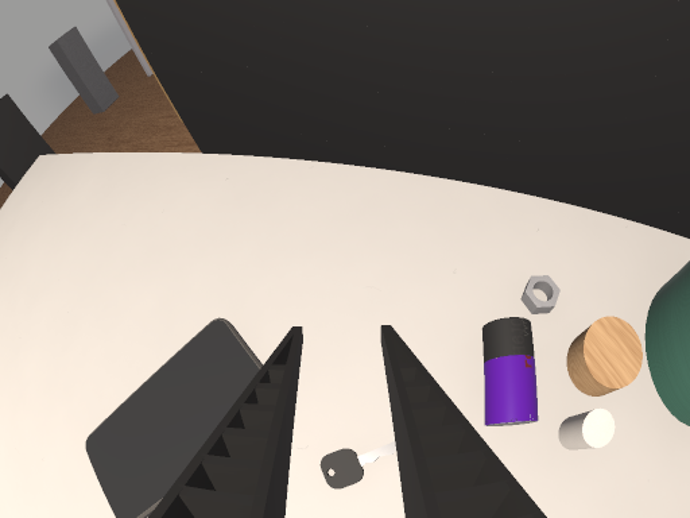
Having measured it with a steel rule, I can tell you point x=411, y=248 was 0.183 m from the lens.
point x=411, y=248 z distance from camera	0.183 m
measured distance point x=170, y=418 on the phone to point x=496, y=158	0.582 m
